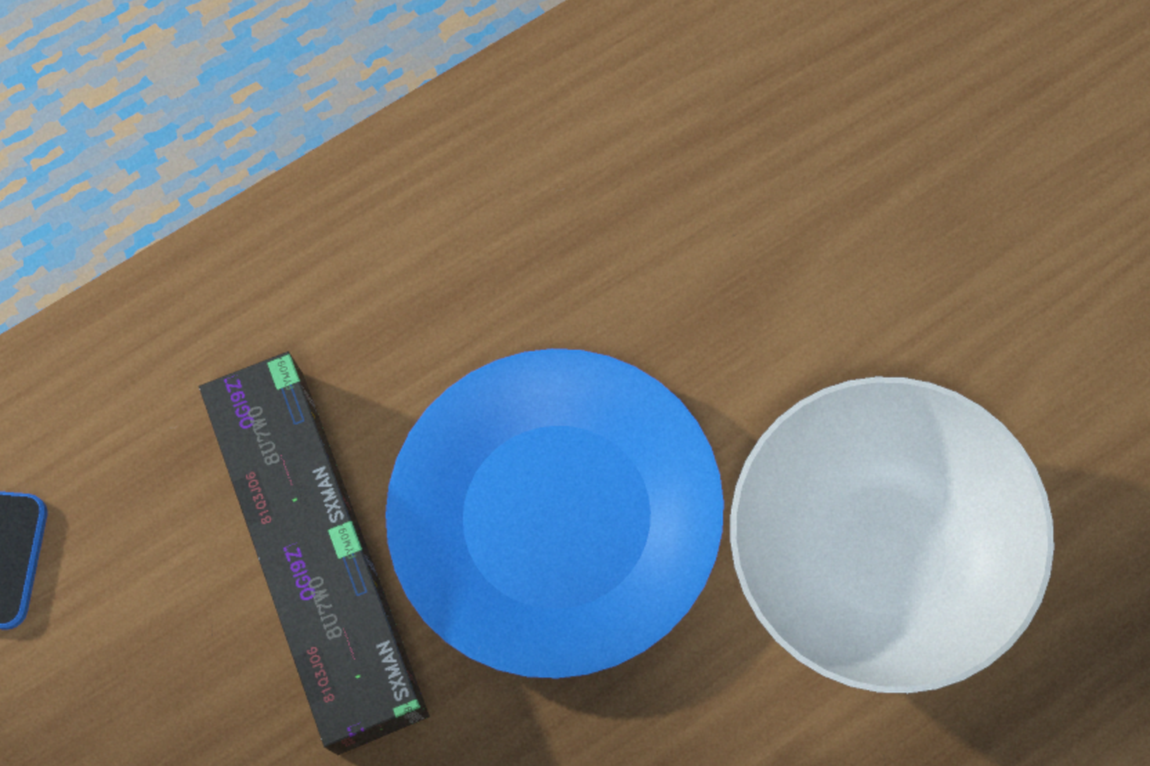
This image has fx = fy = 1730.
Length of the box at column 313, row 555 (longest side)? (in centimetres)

20.6 cm, roughly.

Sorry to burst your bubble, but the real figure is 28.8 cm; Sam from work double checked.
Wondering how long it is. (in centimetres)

It's 28.8 cm long.

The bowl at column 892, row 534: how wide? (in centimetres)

22.7 cm

